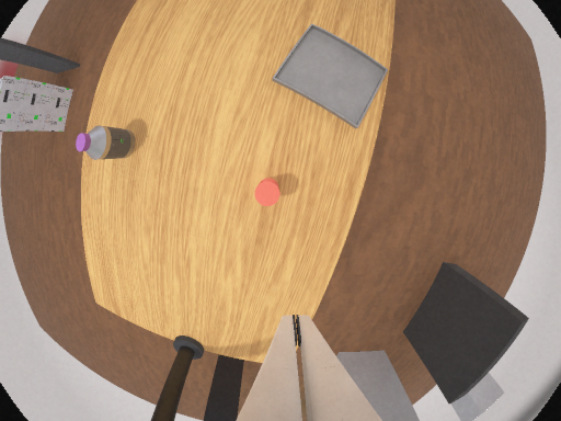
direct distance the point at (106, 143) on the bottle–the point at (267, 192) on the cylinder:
29cm
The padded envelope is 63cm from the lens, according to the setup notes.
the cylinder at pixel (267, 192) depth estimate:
29cm
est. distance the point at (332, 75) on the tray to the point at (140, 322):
77cm
